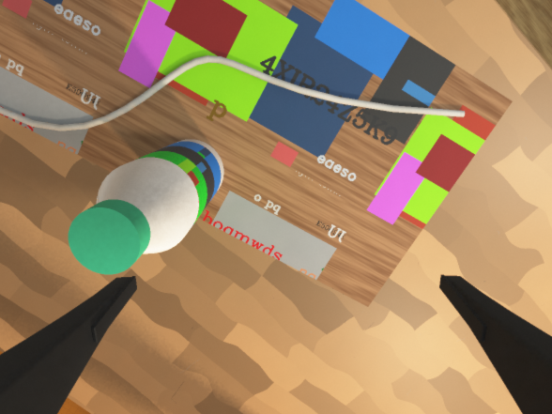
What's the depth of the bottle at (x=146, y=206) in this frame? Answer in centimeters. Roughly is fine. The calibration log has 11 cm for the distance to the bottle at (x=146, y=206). Depth: 11 cm.
